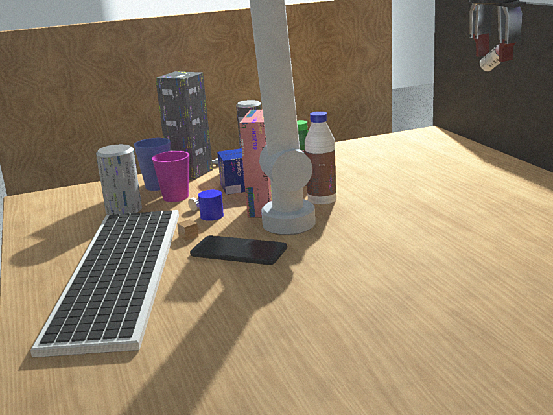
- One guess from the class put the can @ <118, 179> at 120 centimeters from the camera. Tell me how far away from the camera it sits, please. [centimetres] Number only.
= 121.9
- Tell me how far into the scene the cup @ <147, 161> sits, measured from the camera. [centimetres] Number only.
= 134.7
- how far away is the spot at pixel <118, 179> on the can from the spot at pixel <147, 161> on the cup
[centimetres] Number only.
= 13.8
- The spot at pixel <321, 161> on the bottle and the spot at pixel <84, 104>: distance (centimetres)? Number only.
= 70.7
